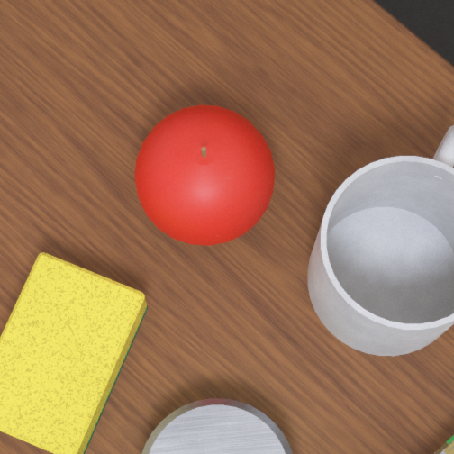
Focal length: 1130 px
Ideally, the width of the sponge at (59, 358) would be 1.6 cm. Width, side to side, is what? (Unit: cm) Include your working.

Distance from the camera ≈ 62.0 cm
Edge pixels: (2, 332), (115, 381)
Span in pixels = √((115 - 2)² + (381 - 332)²) = 123 px
Actual span = distance from the camera × span in pixels / focal length = 62.0 × 123 / 1130 = 6.7 cm
